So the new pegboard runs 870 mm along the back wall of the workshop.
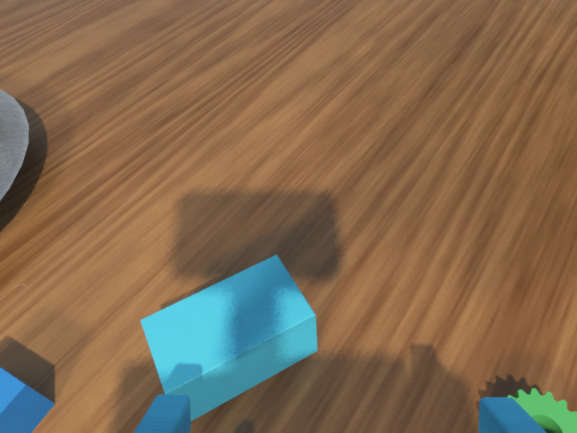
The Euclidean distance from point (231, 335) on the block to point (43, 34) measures 332 mm.
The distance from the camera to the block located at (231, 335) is 140 mm.
